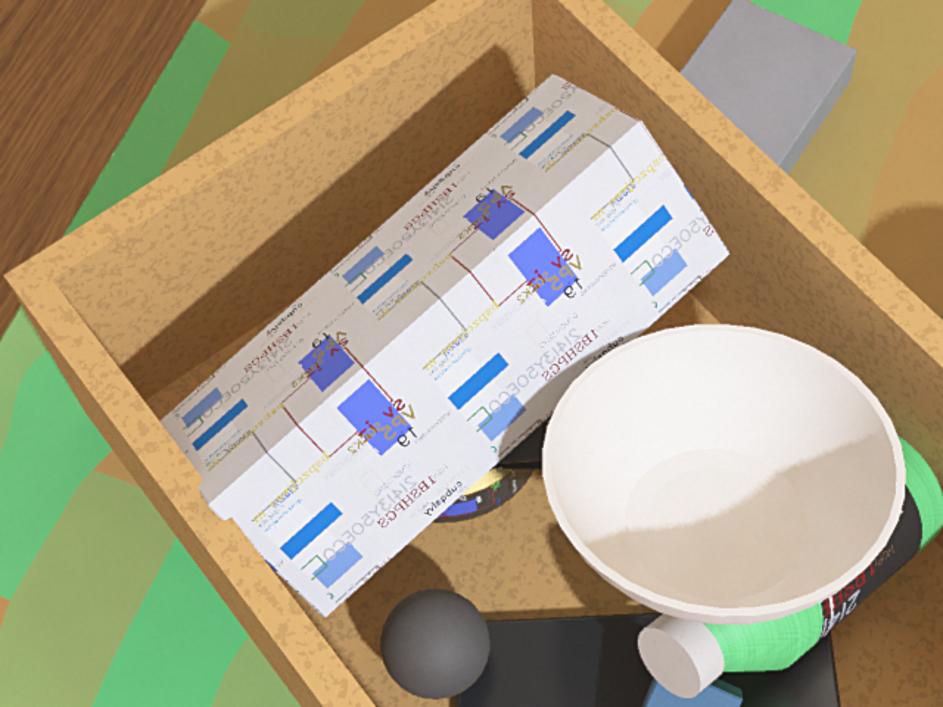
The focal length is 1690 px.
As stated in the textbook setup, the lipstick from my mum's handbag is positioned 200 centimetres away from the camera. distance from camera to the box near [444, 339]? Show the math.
Actual span ≈ 20.1 cm
Endpoints: (238, 523), (657, 146)
Span in the image = √((657 - 238)² + (523 - 146)²) = 564 px
Depth = focal length · actual span / span in the image = 1690 · 20.1 / 564 = 60.2 cm
